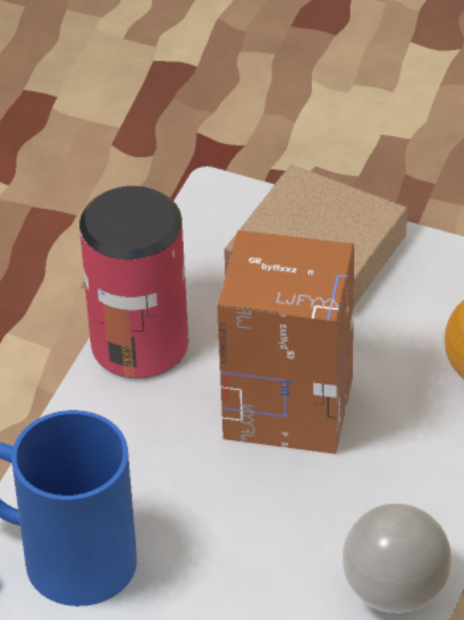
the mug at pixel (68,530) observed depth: 1.6 m
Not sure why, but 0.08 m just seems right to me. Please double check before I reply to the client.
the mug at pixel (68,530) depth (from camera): 1.6 m
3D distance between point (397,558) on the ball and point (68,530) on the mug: 0.2 m
